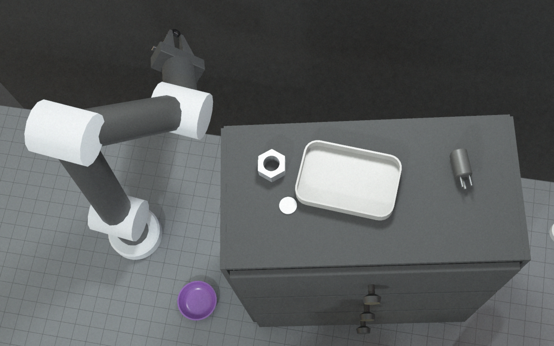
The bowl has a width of 8 cm.
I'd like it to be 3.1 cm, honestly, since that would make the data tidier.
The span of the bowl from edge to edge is 8 cm.
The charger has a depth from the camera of 109.7 cm.
